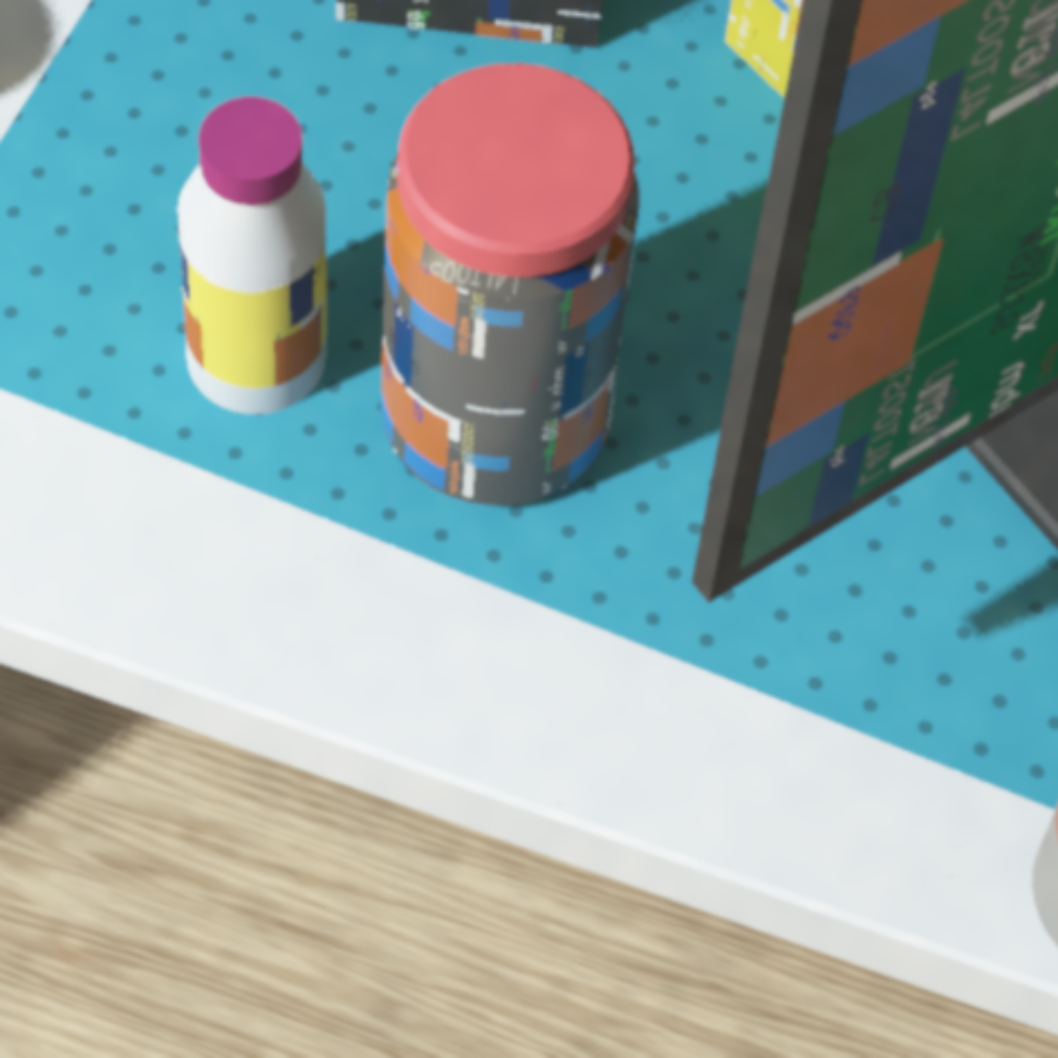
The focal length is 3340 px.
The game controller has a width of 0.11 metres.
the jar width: 0.07 metres.
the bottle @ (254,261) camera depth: 0.98 metres.
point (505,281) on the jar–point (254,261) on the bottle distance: 0.09 metres.
